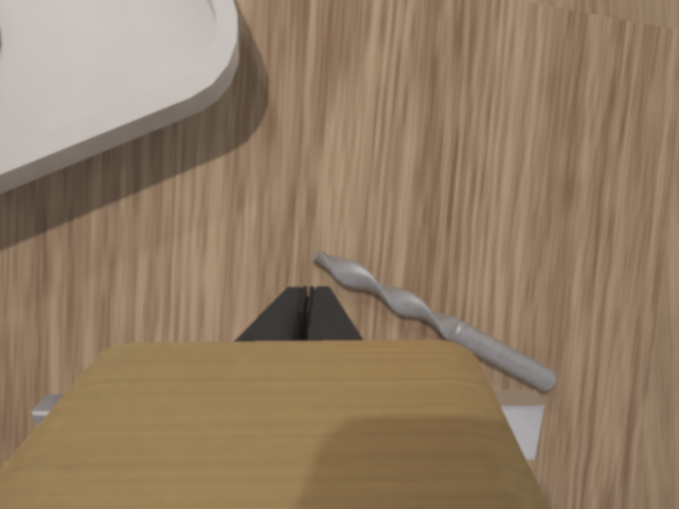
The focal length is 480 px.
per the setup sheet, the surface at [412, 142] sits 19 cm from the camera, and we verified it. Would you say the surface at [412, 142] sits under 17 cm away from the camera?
no
